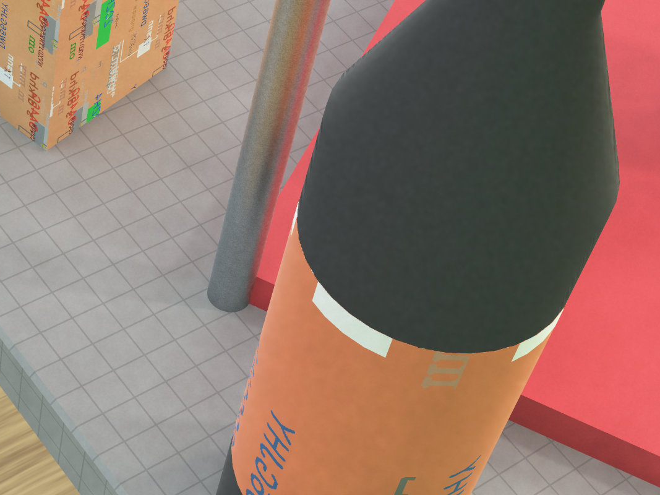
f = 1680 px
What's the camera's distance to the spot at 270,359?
47 centimeters

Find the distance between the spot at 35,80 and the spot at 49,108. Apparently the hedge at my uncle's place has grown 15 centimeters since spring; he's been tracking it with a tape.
1.2 centimeters

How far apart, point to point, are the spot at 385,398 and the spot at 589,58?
11 centimeters

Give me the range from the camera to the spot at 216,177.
64.8 centimeters

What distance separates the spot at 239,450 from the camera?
51 centimeters

